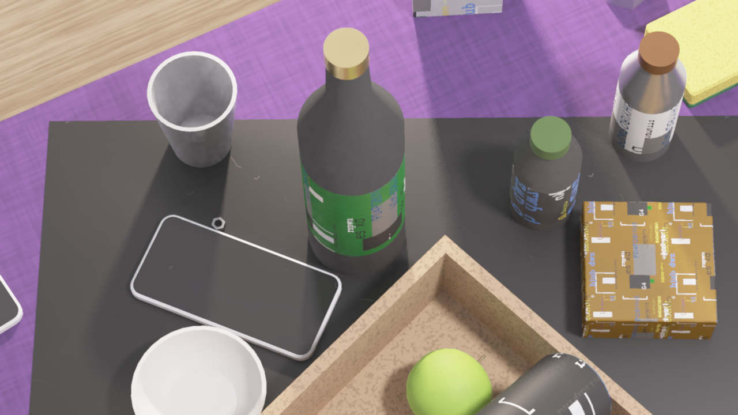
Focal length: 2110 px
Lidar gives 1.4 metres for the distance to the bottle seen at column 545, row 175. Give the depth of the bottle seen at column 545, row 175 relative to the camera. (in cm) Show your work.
Depth: about 140.0 cm (your figure)
There's nothing to calculate: the depth is 140.0 cm.
